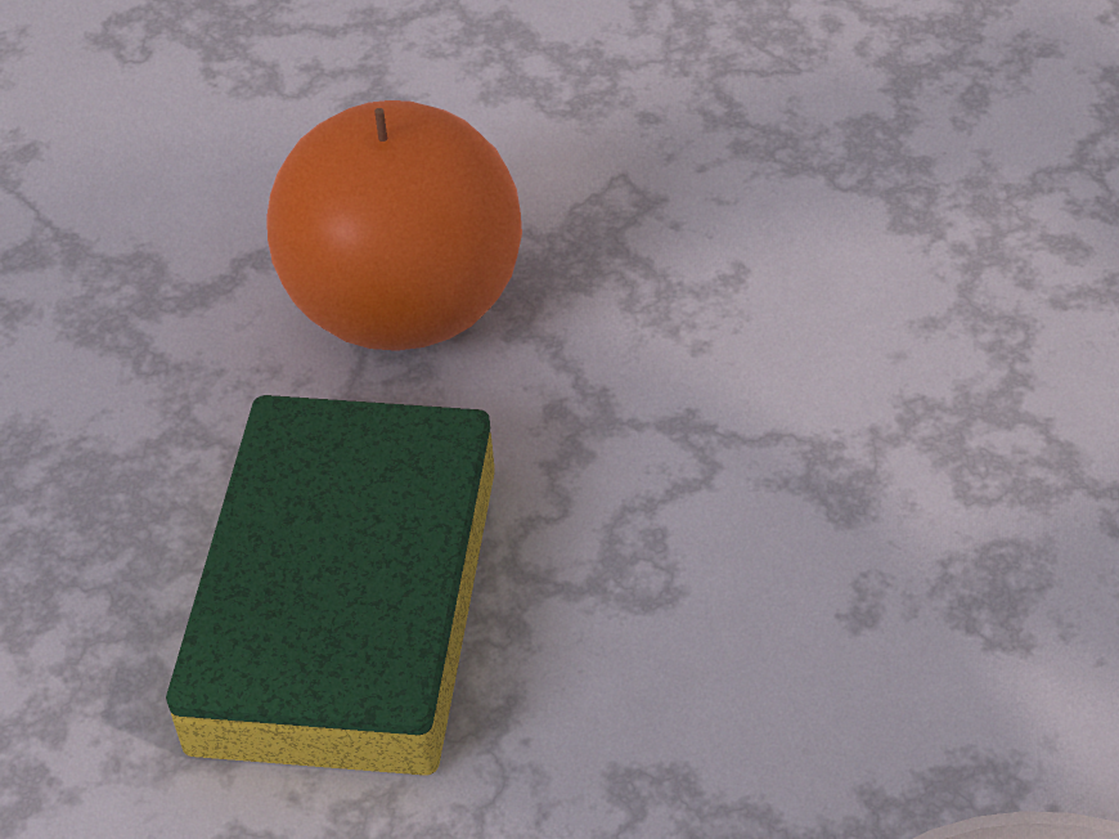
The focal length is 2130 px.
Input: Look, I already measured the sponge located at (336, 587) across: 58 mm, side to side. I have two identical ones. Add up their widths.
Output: Going by the figure you gave, it's 116 mm.
